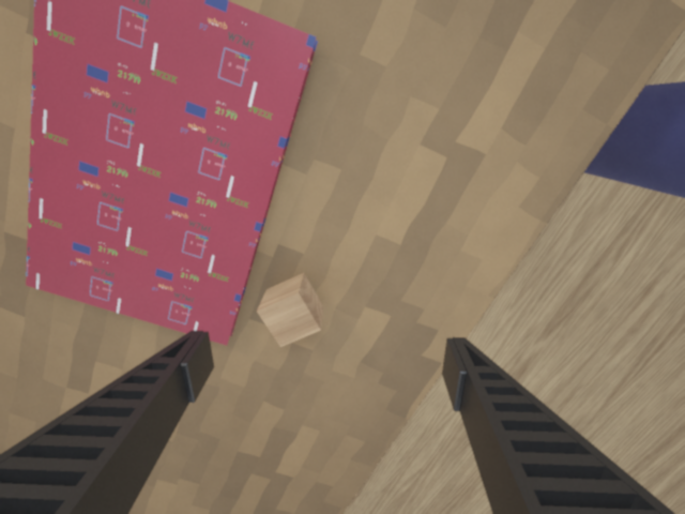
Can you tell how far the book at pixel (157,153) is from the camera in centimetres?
~23.1 centimetres
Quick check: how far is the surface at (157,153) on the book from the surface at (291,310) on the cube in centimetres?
~13.5 centimetres
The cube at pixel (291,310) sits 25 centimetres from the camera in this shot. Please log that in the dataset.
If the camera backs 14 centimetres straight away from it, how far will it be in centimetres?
39 centimetres
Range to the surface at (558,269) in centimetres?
~100.5 centimetres
